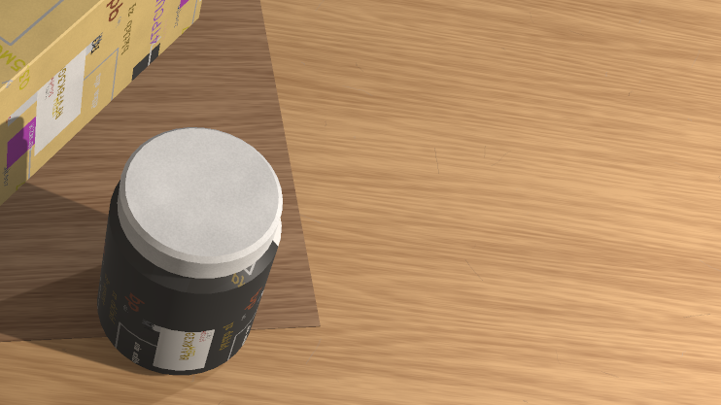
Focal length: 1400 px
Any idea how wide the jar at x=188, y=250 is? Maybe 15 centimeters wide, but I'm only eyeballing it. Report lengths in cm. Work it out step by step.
Distance from the camera ≈ 55.5 cm
Endpoints: (104, 239), (272, 263)
Apparent size = √((272 - 104)² + (263 - 239)²) = 170 px
Actual size = distance from the camera · apparent size / focal length = 55.5 · 170 / 1400 = 6.7 cm
